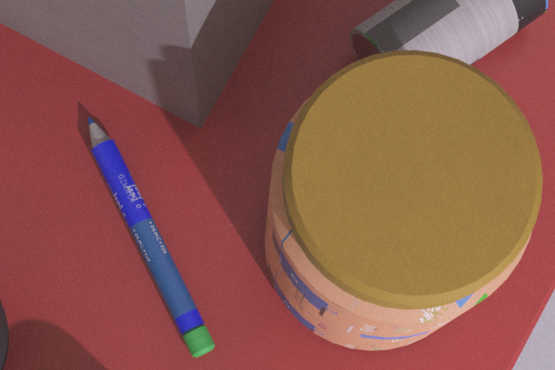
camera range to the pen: 399 mm
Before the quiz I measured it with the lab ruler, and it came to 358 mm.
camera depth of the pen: 358 mm
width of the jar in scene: 63 mm
